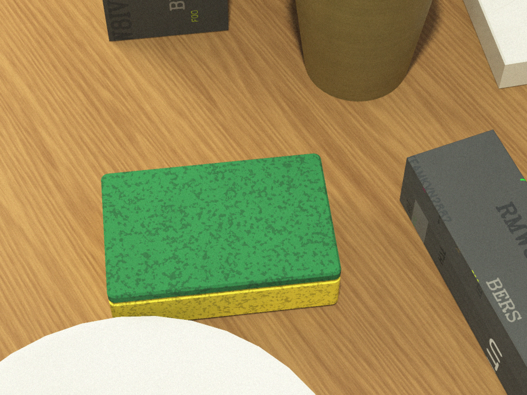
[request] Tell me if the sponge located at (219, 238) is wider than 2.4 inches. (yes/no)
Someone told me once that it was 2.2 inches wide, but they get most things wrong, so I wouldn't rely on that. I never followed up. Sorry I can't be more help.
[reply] Yes
